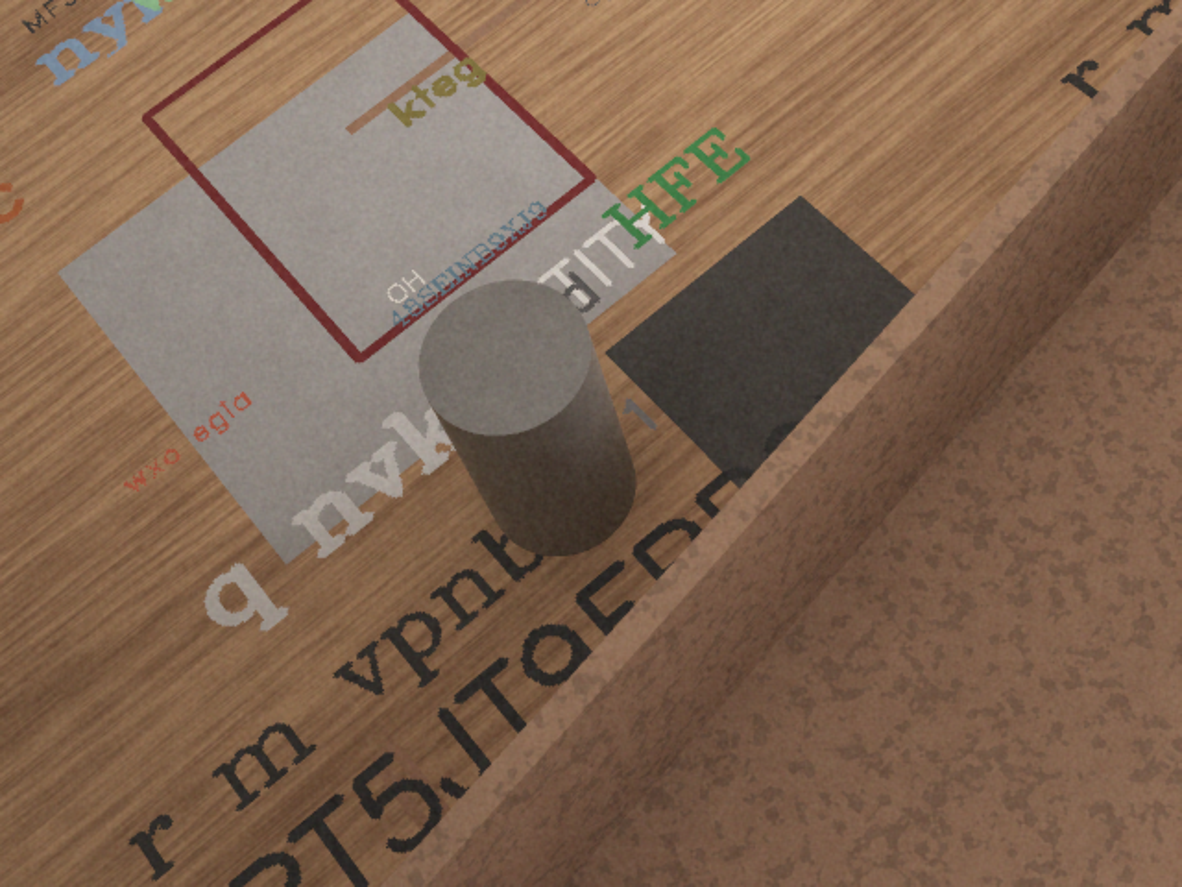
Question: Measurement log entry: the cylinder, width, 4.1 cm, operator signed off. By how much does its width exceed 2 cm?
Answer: It works out to 2.1 cm.

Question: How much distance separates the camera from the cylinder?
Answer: The camera is 37.7 cm from the cylinder.

